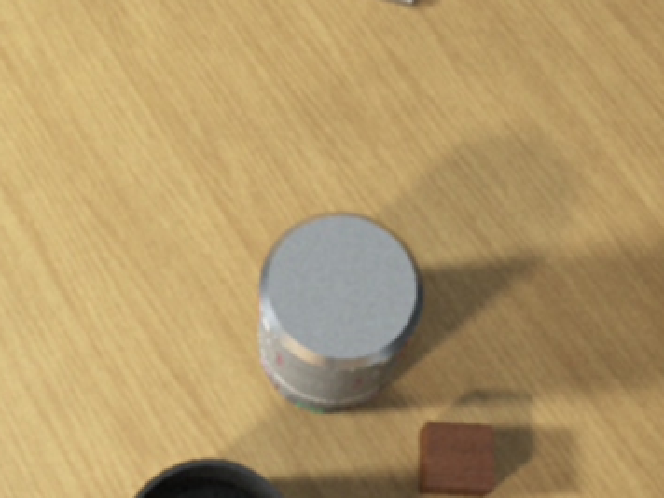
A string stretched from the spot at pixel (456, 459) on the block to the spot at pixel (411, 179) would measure 16 cm.
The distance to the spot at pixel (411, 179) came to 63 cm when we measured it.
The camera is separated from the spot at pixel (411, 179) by 63 cm.
